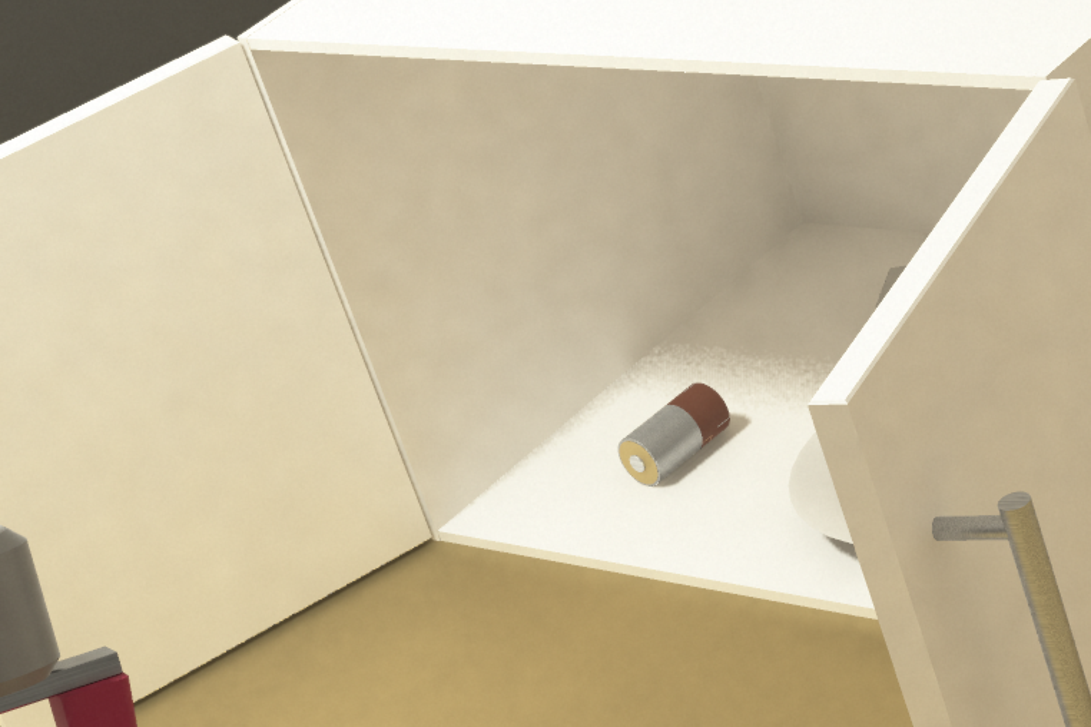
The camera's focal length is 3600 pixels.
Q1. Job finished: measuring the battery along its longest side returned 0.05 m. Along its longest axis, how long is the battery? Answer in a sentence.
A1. It's 0.05 m long.

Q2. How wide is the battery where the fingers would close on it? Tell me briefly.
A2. 0.02 m

